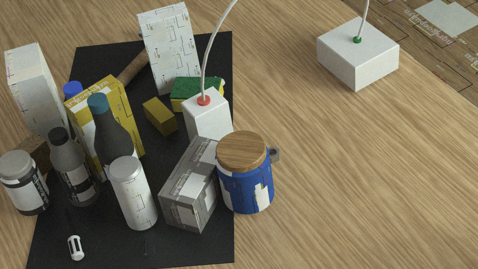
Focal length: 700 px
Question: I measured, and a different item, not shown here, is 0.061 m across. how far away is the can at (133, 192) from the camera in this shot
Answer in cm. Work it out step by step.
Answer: Physical size ≈ 5.1 cm
Edge pixels: (117, 198), (149, 187)
Size in pixels = √((149 − 117)² + (198 − 187)²) = 34 px
Distance = focal length × physical size ÷ size in pixels = 700 × 5.1 ÷ 34 = 105.0 cm
